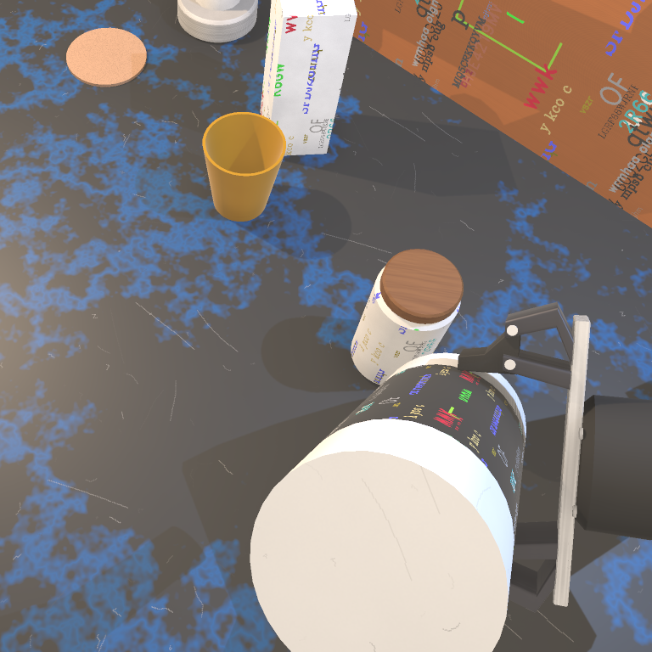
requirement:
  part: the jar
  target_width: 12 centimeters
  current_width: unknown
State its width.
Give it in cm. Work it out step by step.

Distance ≈ 67.5 cm
Edges: (370, 296), (440, 338)
Size in the image = √((440 − 370)² + (338 − 296)²) = 82 px
Focal length ≈ 760 px
Real size = distance × size in the image / focal length = 67.5 × 82 / 760 = 7.3 cm
